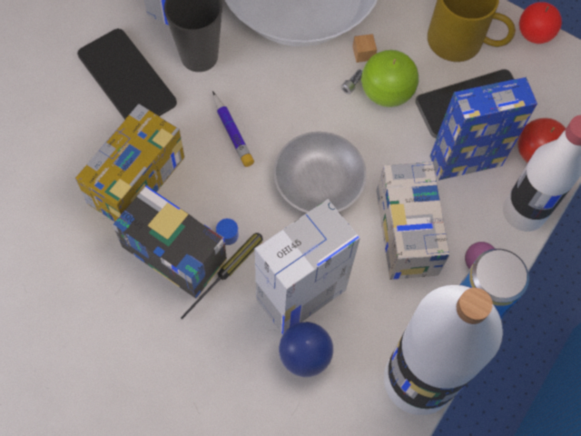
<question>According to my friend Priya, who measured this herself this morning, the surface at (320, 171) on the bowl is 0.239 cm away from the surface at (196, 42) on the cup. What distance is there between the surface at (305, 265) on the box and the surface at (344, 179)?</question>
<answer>Approx. 0.268 metres</answer>
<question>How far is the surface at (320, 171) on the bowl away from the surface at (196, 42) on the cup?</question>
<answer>0.239 cm can't be right. It looks like about 0.239 metres.</answer>
